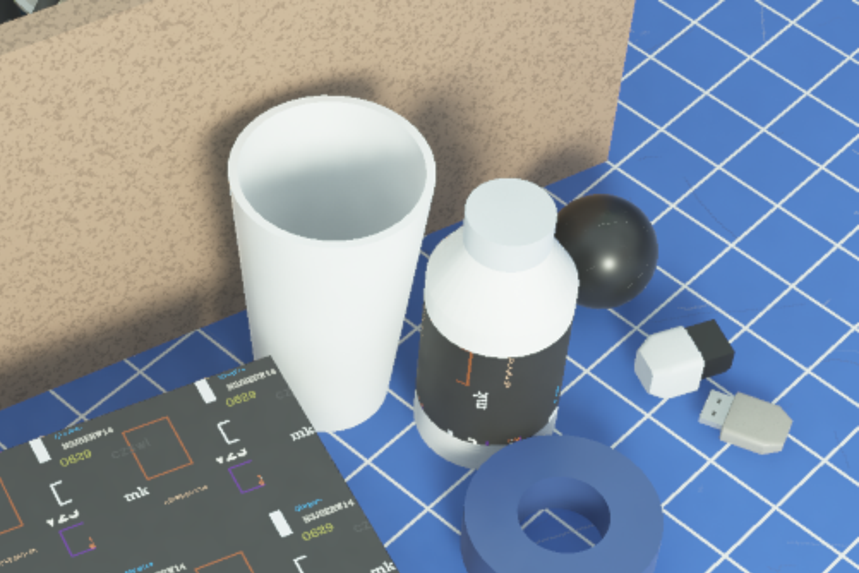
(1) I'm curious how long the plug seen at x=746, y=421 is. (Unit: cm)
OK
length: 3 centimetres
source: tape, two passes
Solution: 3 centimetres.
